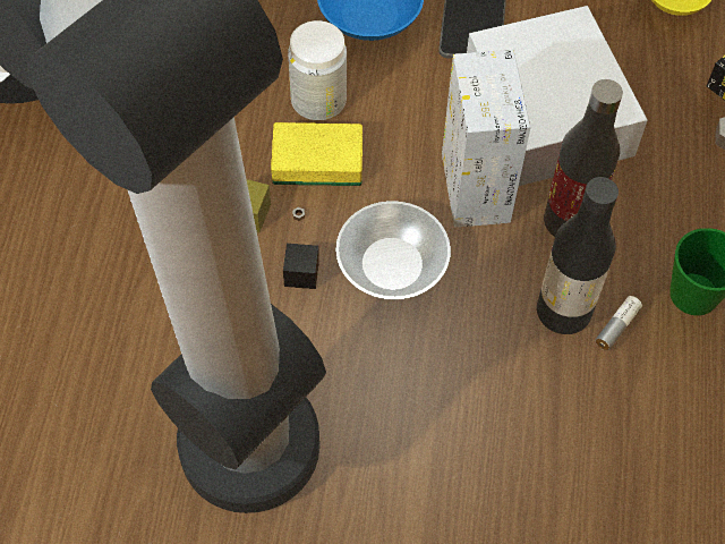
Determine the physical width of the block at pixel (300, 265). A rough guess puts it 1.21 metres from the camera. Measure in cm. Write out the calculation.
Distance ≈ 134.9 cm
Edge pixels: (283, 264), (317, 267)
Apparent size = √((317 − 283)² + (267 − 264)²) = 34 px
Focal length ≈ 1270 px
Real size = distance × apparent size / focal length = 134.9 × 34 / 1270 = 3.6 cm
